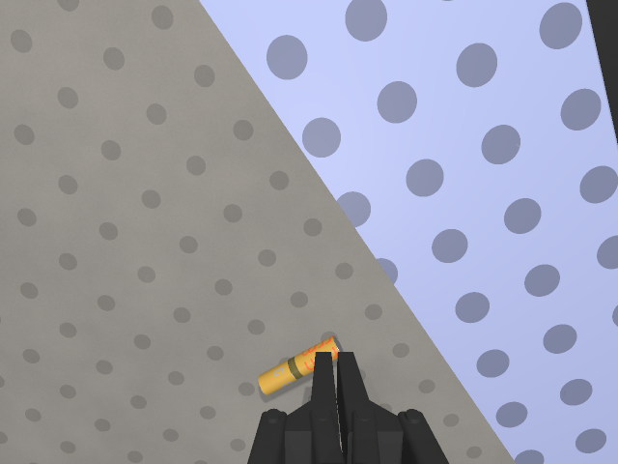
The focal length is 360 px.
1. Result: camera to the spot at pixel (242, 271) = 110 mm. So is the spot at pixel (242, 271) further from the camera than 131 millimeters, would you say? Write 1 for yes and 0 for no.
0
